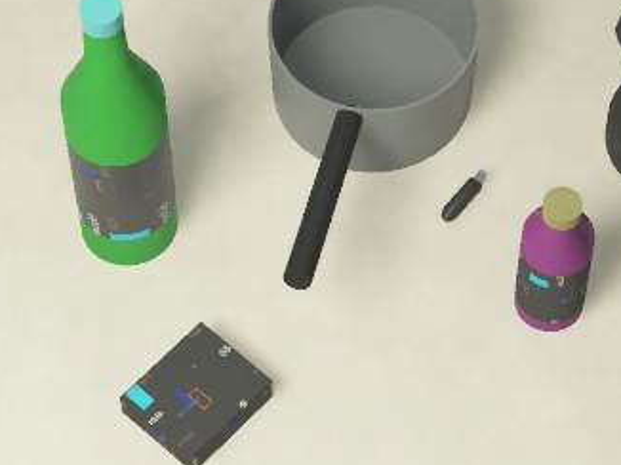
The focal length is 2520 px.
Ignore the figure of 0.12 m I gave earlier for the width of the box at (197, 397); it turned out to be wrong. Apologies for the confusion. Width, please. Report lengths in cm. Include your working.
Distance from the camera ≈ 188.6 cm
Endpoints: (154, 438), (239, 354)
Size in pixels = √((239 - 154)² + (438 - 354)²) = 120 px
Physical size = distance from the camera × size in pixels / focal length = 188.6 × 120 / 2520 = 9.0 cm
